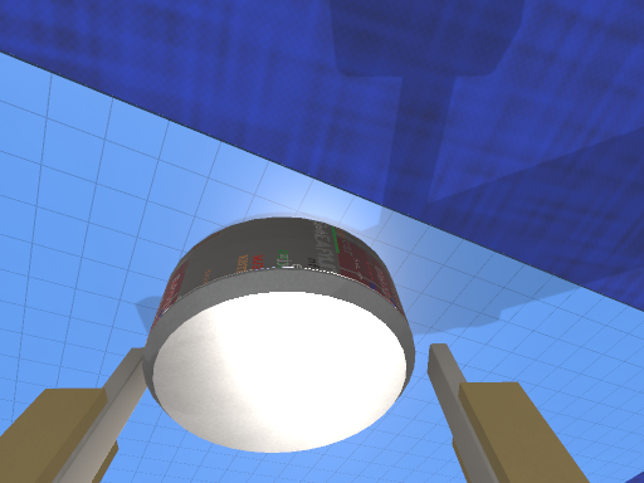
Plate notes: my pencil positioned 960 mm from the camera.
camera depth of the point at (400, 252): 143 mm.
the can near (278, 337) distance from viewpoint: 112 mm.
